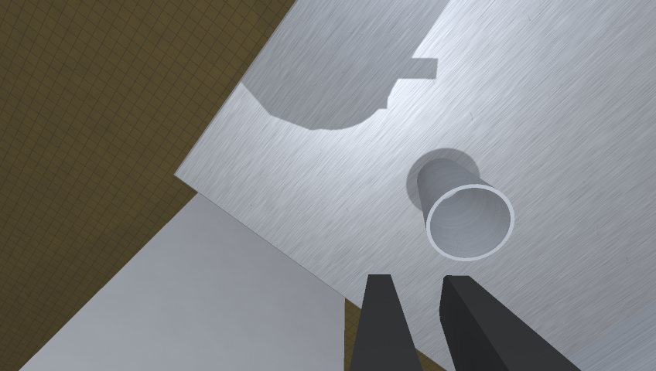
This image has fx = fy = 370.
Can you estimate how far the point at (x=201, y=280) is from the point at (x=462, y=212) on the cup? 604 millimeters
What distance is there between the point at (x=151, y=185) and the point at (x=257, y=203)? 1133 millimeters
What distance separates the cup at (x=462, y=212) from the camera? 349 millimeters
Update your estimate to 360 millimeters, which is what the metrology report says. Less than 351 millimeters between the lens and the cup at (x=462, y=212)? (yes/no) No
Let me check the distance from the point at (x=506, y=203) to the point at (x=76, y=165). 1567 millimeters
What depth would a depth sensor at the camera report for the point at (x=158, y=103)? 1295 millimeters
